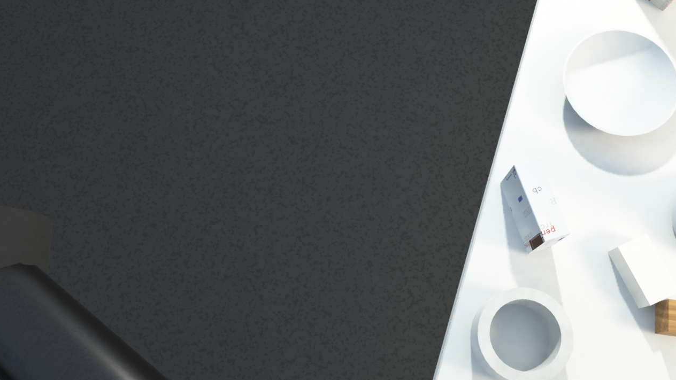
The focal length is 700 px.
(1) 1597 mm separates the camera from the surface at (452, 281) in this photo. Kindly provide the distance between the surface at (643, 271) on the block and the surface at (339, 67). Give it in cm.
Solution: ~115.3cm
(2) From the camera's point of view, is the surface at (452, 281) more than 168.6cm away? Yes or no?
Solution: no
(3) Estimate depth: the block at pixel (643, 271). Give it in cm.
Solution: ~70.5cm
